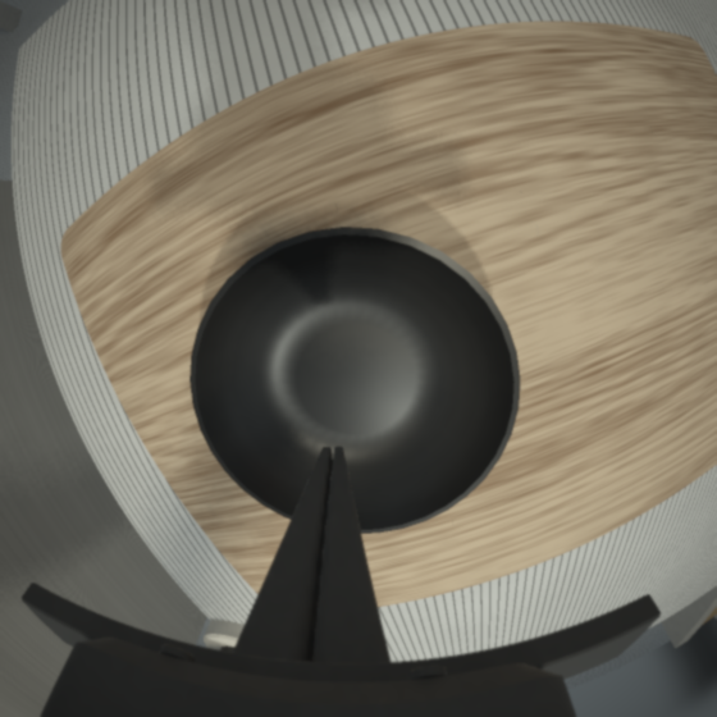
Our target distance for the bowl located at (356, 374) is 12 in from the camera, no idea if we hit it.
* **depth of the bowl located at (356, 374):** 6.8 in
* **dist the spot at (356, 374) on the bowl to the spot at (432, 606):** 9 in
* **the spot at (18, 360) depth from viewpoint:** 13.2 in
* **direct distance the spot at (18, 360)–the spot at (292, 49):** 21.4 in
